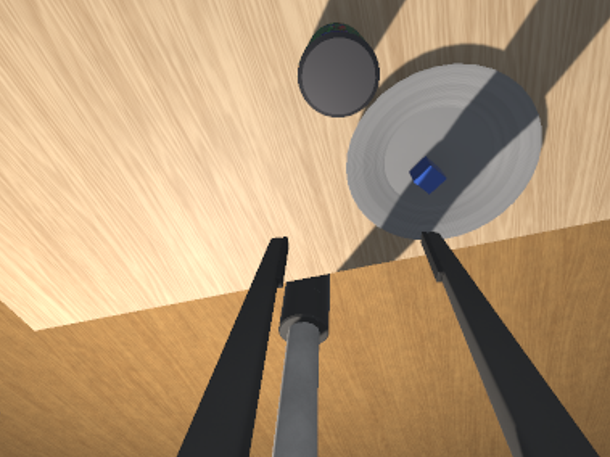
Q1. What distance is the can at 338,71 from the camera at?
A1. approx. 0.245 m

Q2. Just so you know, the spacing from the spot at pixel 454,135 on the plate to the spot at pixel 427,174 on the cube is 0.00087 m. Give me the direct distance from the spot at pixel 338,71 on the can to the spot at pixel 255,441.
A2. approx. 2.785 m

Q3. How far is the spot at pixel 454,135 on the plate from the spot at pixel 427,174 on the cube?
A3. It looks closer to 0.06 m, so I'd double-check that 0.00087 m.

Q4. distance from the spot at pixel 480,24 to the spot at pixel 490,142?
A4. approx. 0.136 m

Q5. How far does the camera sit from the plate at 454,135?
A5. approx. 0.384 m

